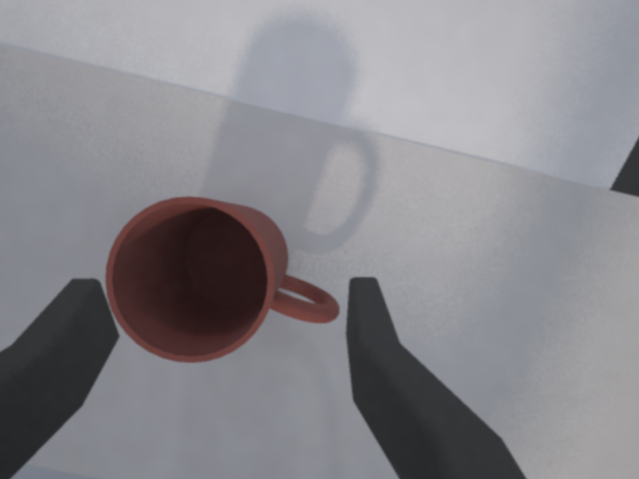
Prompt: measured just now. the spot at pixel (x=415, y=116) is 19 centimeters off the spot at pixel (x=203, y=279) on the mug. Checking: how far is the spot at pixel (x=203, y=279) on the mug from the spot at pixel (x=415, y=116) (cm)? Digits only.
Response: 19

